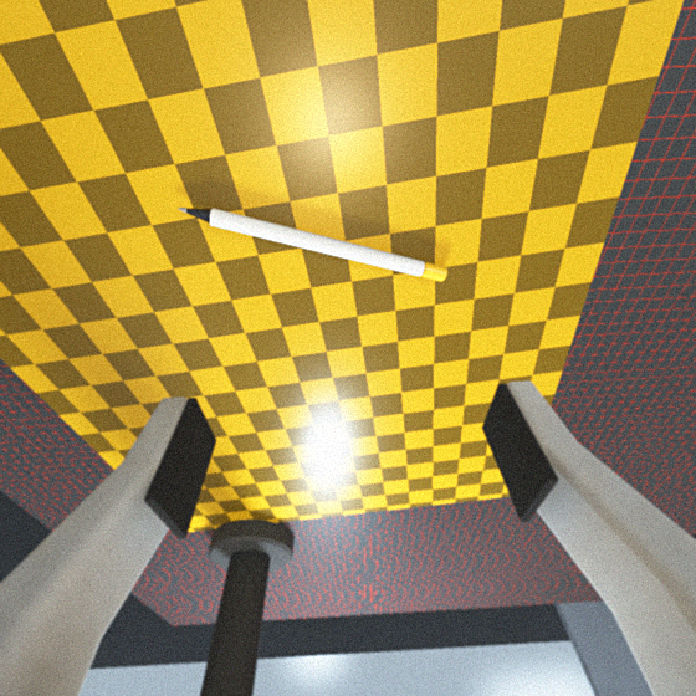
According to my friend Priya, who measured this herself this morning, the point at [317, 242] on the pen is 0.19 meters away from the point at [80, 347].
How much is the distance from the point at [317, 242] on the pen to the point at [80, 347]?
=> 0.19 meters
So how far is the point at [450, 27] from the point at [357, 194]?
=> 0.077 meters
